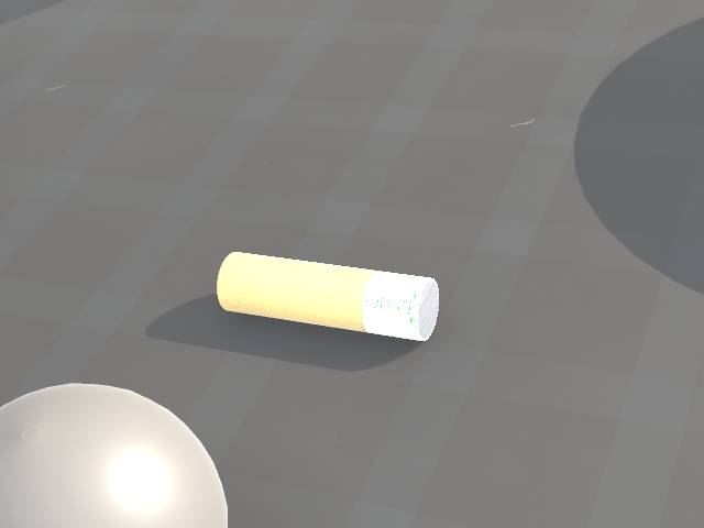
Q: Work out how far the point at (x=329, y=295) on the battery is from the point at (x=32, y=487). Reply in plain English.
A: Around 12.4cm, point to point.
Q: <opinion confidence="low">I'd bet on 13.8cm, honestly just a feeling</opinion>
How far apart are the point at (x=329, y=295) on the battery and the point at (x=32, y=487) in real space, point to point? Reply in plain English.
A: I'd say 12.4cm.
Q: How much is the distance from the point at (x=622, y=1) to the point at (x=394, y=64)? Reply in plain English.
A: Approximately 9.4cm.
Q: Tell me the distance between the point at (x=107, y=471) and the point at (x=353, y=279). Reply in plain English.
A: roughly 11.8cm
